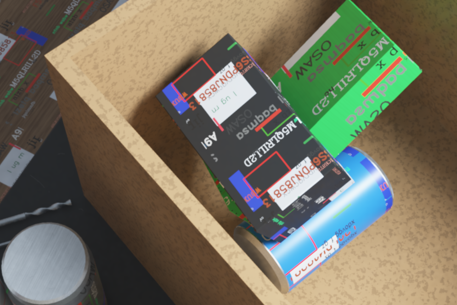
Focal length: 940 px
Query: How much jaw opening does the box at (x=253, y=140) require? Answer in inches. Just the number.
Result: 2.9
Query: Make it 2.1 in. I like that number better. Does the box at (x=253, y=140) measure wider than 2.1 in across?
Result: Yep.
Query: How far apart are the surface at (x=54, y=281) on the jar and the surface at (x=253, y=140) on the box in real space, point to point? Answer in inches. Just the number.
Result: 6.8
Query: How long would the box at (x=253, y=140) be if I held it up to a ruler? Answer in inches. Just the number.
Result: 5.7
